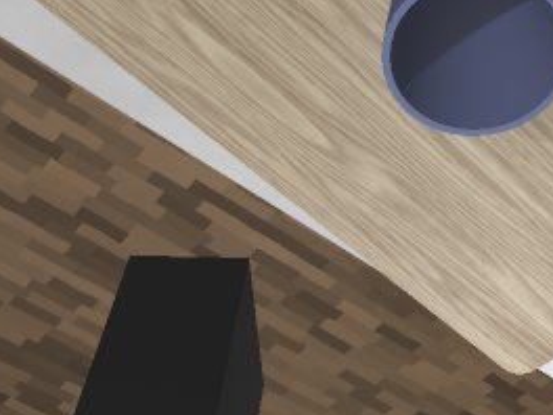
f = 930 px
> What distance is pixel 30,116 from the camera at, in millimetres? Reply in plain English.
1448 millimetres.
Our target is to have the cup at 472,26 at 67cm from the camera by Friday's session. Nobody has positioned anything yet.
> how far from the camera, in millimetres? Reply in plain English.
398 millimetres.
